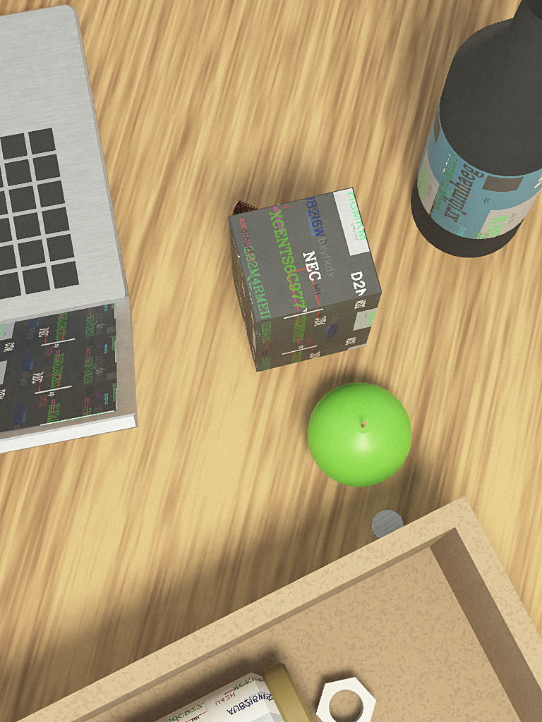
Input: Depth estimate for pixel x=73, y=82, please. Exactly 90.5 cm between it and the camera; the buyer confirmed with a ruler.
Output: The camera is 90.5 cm from pixel x=73, y=82.
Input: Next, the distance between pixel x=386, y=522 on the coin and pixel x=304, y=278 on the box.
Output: 18.5 cm
